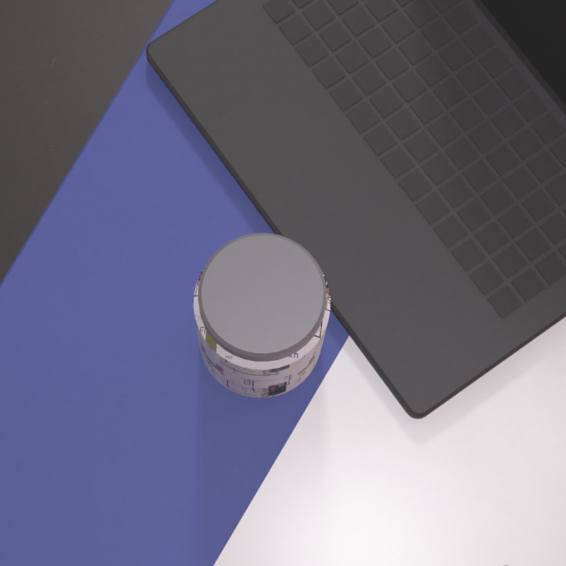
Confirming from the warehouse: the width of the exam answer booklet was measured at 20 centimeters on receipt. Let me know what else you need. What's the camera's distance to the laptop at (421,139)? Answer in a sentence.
The distance between the lens and the laptop at (421,139) is 88.8 centimeters.

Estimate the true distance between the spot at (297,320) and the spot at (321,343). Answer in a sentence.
The distance from the spot at (297,320) to the spot at (321,343) is 5.2 centimeters.

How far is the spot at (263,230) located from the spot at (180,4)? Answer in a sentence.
As the crow flies, the spot at (263,230) to the spot at (180,4) is 17 centimeters.

